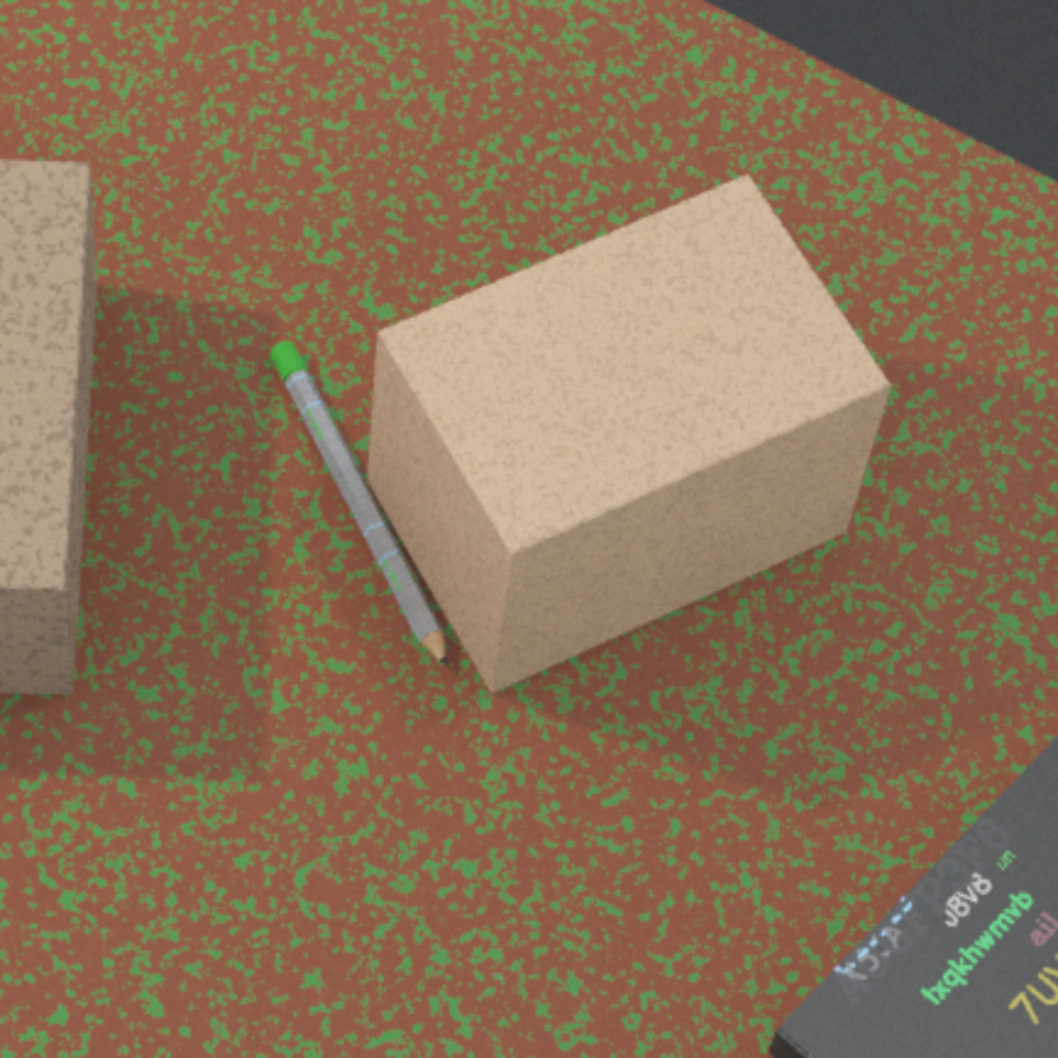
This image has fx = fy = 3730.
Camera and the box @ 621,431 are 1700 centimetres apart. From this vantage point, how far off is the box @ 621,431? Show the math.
1700 centimetres can't be right, so I'll go by the picture.
Actual size ≈ 16.3 cm
Edge pixels: (395, 530), (849, 324)
Apparent size = sqrt((849 - 395)^2 + (530 - 324)^2) = 499 px
Depth = focal length * actual size / apparent size = 3730 * 16.3 / 499 = 121.8 cm
